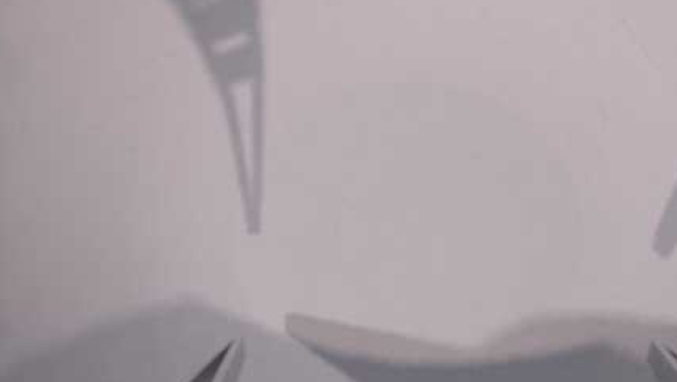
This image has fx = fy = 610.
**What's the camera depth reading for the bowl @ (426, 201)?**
Roughly 13.2 cm.

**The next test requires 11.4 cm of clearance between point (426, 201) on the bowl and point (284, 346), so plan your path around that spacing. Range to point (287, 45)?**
Roughly 12.3 cm.

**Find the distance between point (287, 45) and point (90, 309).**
Roughly 6.9 cm.

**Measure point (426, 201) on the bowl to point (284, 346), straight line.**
Roughly 4.9 cm.

